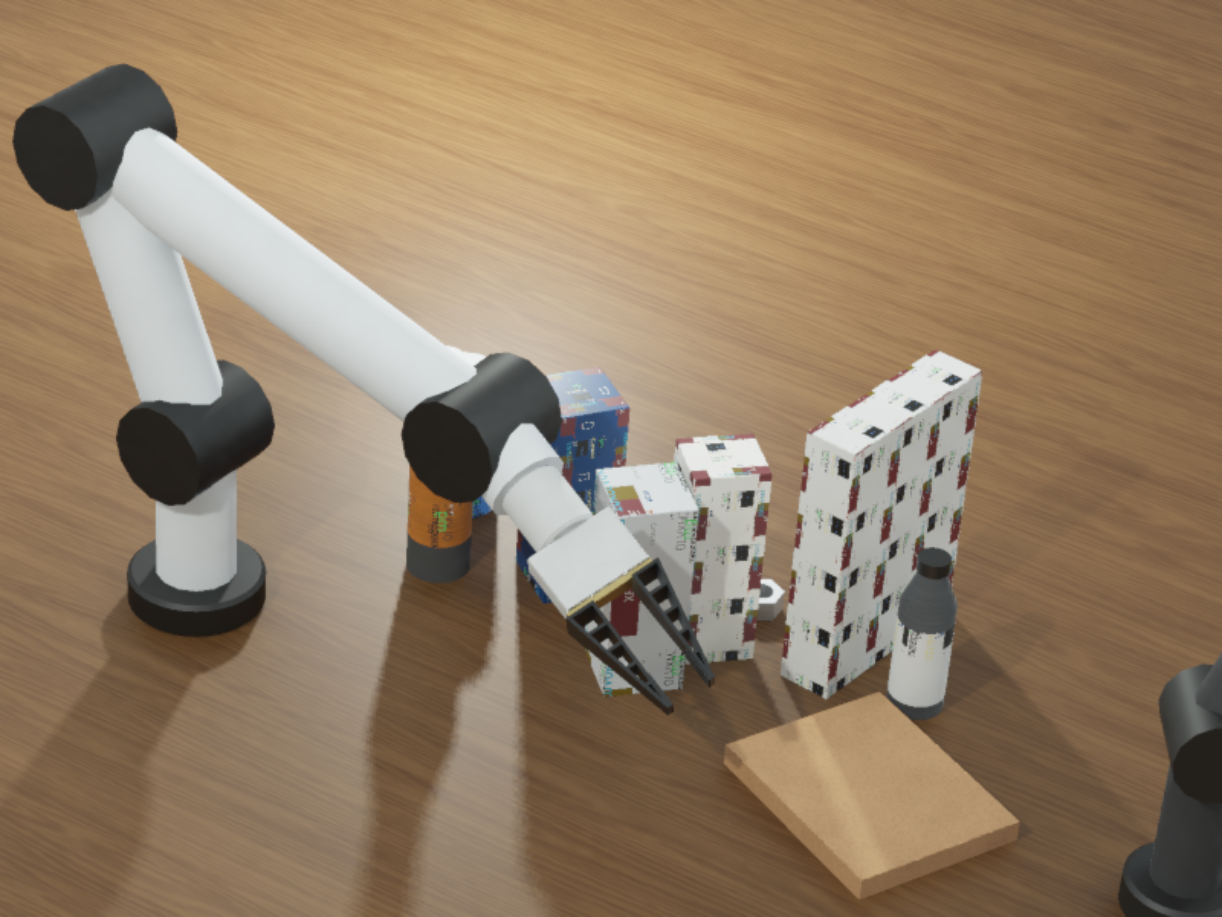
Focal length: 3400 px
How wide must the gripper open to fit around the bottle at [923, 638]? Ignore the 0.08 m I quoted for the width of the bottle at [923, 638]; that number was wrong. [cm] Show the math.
Distance from the camera ≈ 299.7 cm
Opposite edges: (895, 629), (952, 637)
Span in the image = sqrt((952 - 895)^2 + (637 - 629)^2) = 58 px
Actual span = distance from the camera * span in the image / focal length = 299.7 * 58 / 3400 = 5.1 cm
